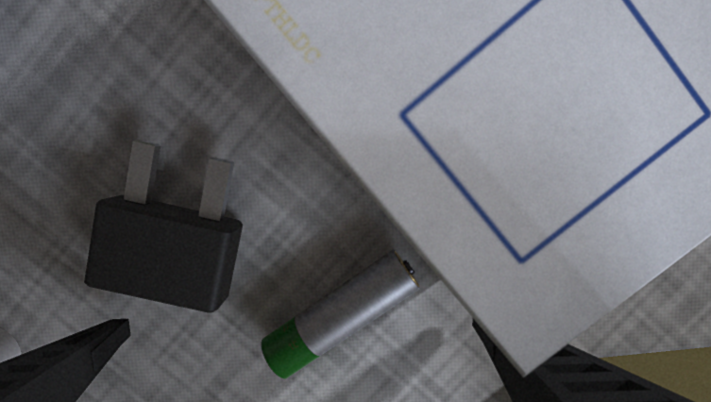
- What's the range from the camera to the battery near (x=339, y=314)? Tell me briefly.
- About 128 millimeters from the camera.
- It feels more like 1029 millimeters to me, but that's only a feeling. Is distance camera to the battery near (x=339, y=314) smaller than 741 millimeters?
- Yes.
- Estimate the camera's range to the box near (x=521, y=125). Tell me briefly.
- 73 millimeters, roughly.
